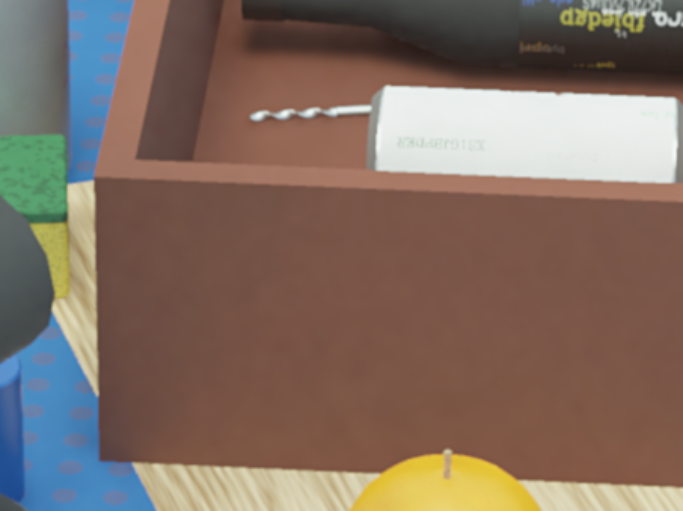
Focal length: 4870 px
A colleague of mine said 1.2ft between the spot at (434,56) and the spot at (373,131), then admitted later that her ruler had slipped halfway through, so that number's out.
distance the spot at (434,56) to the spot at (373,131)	0.6ft
